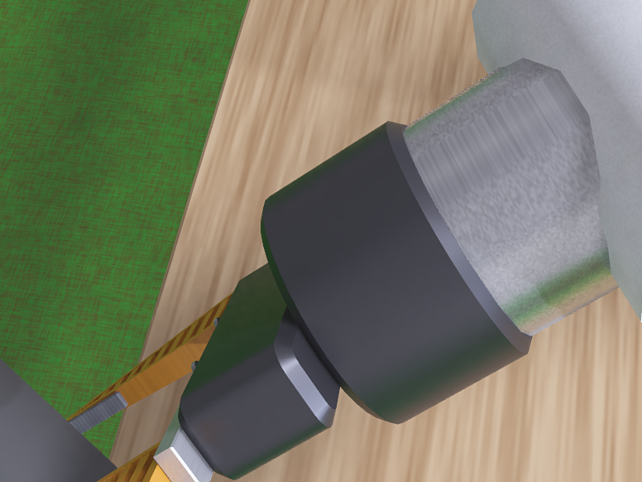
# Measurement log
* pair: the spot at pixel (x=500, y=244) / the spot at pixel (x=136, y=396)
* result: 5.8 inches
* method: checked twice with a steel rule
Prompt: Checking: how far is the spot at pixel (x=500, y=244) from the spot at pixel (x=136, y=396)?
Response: 5.8 inches

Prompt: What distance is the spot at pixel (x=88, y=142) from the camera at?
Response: 66 inches

